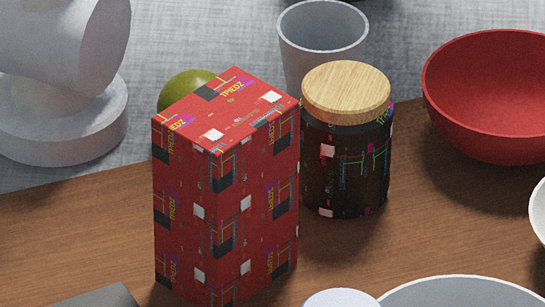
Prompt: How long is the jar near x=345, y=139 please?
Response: 0.13 metres

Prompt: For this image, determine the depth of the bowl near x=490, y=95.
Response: 2.23 metres

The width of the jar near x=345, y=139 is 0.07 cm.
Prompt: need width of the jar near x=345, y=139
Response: Roughly 0.07 metres. The 0.07 cm figure must have the wrong number or unit.

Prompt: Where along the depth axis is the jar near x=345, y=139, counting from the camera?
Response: 2.06 metres

